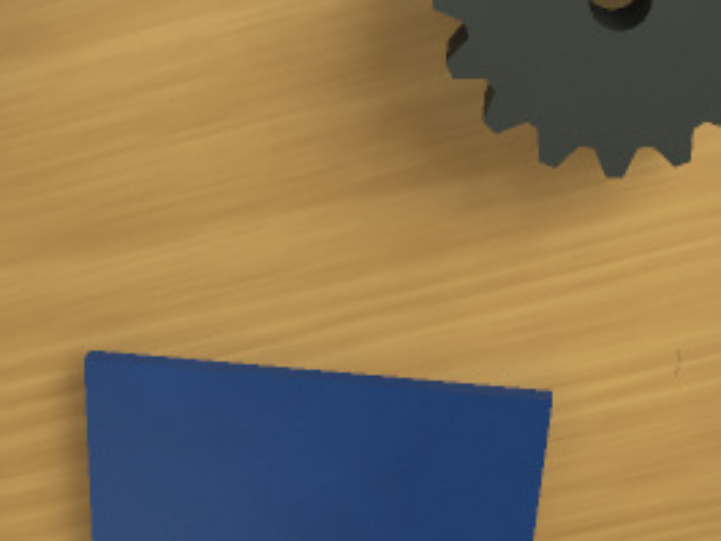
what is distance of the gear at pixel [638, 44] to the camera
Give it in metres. 0.199 m
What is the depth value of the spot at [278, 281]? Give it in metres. 0.236 m
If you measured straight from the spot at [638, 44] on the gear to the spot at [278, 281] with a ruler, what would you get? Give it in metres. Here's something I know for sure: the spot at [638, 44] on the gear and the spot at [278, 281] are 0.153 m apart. 0.153 m
